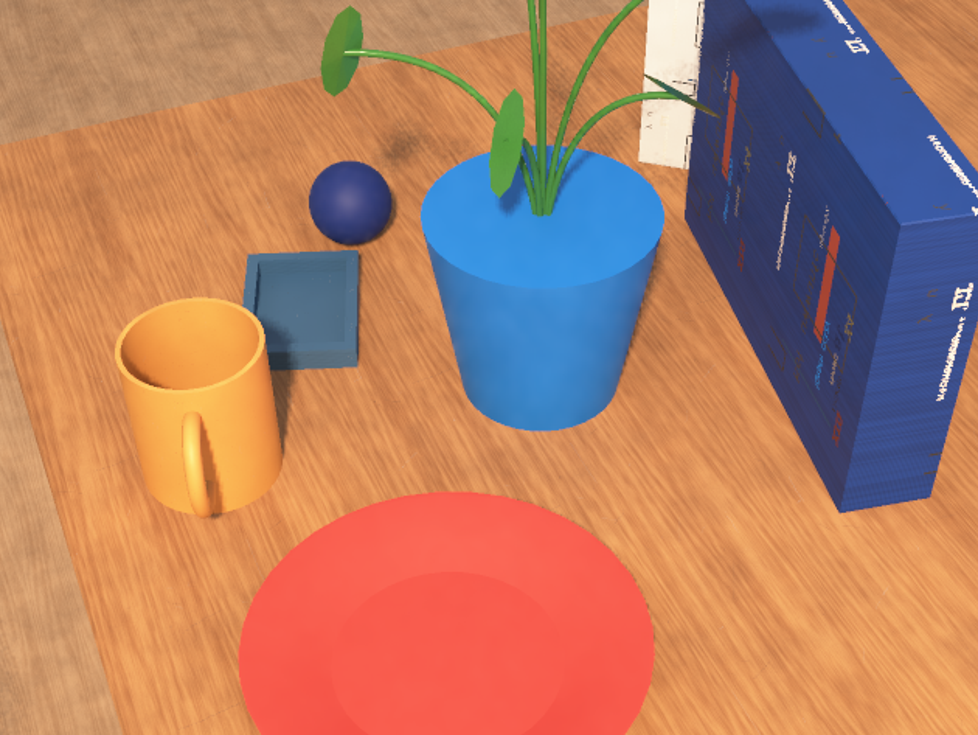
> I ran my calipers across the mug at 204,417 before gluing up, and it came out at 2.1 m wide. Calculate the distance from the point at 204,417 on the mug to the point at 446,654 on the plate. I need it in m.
0.184 m or so.
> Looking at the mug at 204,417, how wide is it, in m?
That 2.1 m doesn't fit this picture. I'd estimate 0.08 m.
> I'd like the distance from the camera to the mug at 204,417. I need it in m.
I'd say 0.83 m.
